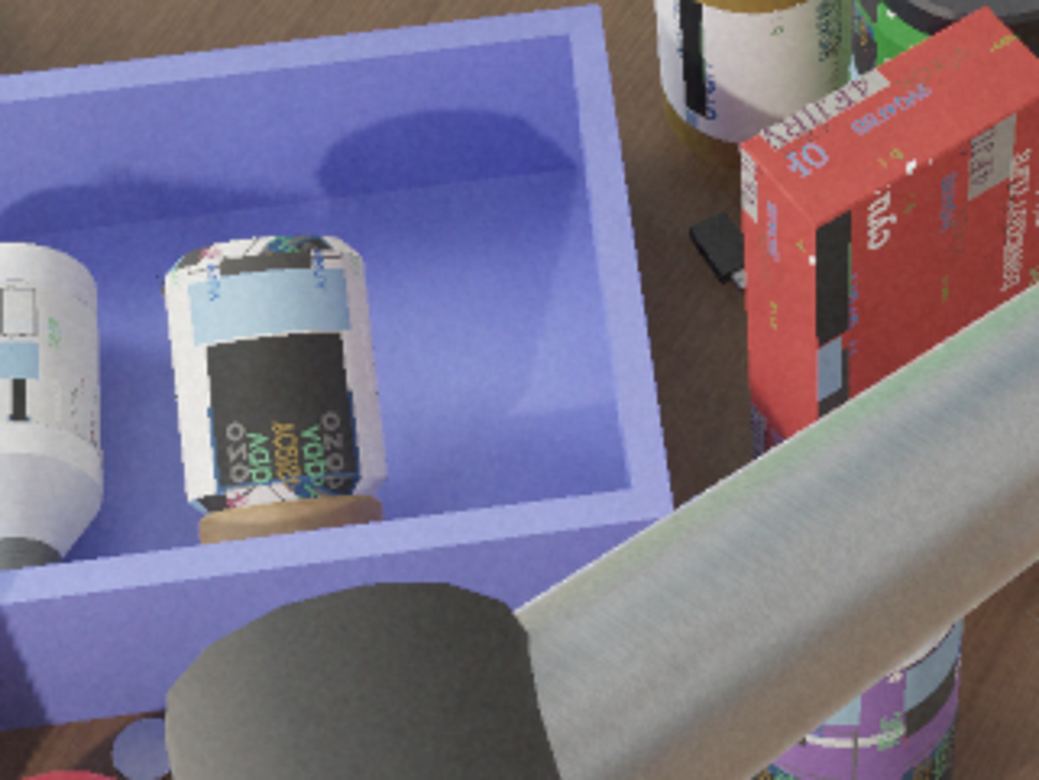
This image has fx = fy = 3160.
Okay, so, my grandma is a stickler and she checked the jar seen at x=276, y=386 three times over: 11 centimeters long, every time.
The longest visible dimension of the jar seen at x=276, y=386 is 11 centimeters.
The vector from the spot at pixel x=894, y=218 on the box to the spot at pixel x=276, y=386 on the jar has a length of 24.1 centimeters.
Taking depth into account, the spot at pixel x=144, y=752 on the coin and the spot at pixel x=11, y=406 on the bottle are 14 centimeters apart.
